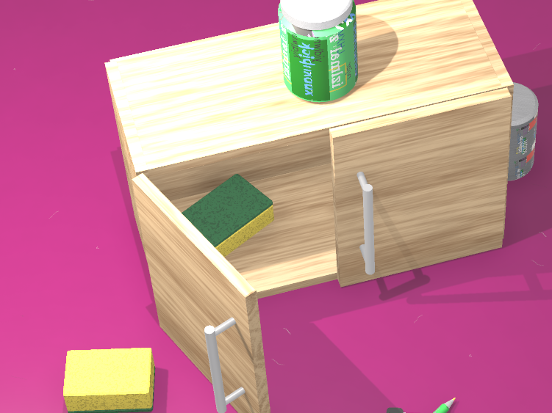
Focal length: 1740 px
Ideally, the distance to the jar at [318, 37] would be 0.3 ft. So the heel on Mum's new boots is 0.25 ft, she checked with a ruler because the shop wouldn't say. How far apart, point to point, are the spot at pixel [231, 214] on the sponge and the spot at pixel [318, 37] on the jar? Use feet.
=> 1.1
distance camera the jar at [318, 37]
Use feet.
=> 6
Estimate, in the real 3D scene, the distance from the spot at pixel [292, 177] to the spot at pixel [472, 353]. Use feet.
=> 1.1
